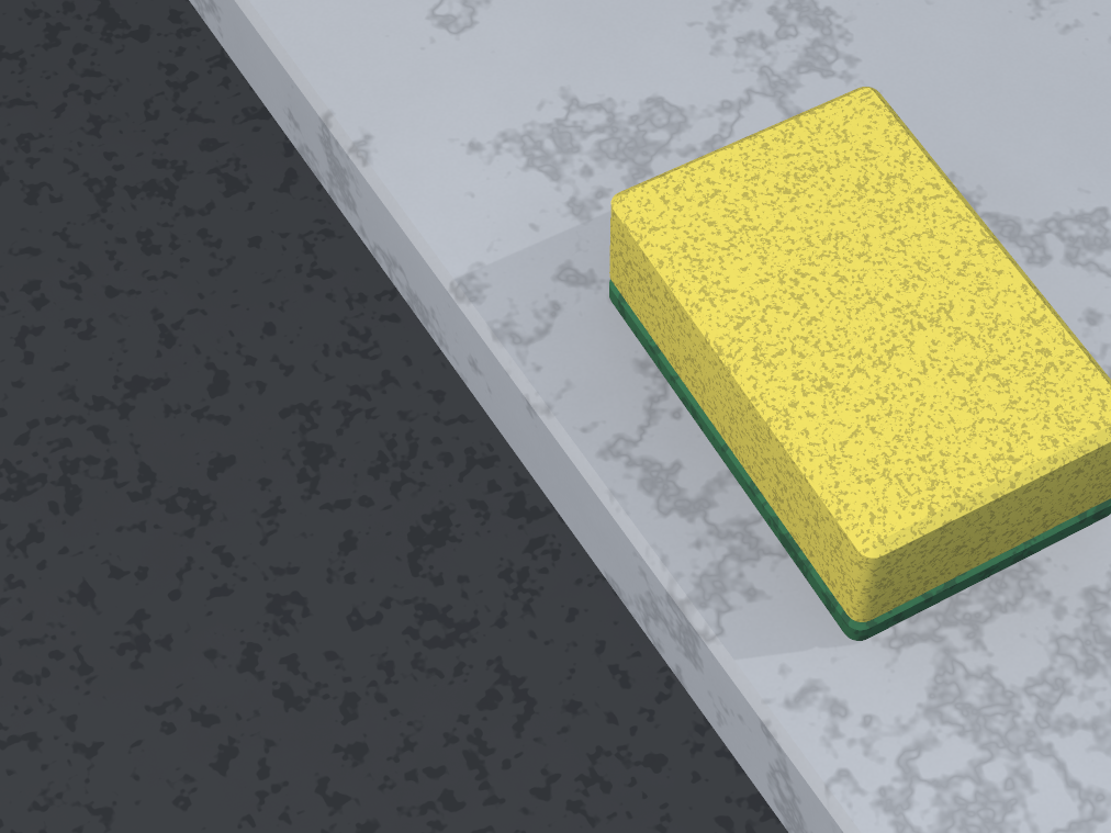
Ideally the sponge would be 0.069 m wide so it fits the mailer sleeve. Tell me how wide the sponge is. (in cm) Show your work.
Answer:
Depth ≈ 53.4 cm
Opposite edges: (719, 455), (1007, 252)
Span in the image = √((1007 − 719)² + (455 − 252)²) = 352 px
Focal length ≈ 2790 px
True span = depth × span in the image / focal length = 53.4 × 352 / 2790 = 6.7 cm
